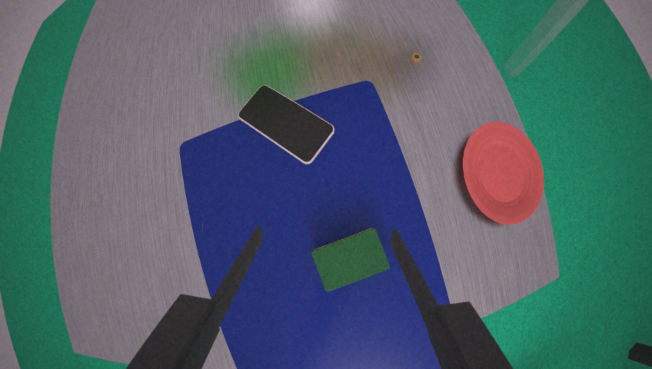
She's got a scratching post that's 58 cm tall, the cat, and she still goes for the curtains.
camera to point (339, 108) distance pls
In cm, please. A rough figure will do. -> 43 cm.
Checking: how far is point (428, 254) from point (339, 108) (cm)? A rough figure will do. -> 28 cm.
